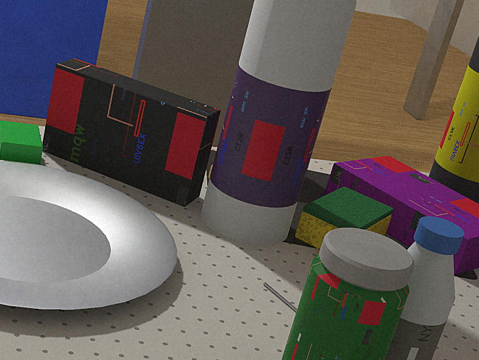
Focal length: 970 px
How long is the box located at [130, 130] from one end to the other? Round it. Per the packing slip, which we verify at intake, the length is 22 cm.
22 cm

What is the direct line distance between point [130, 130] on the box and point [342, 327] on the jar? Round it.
54 cm

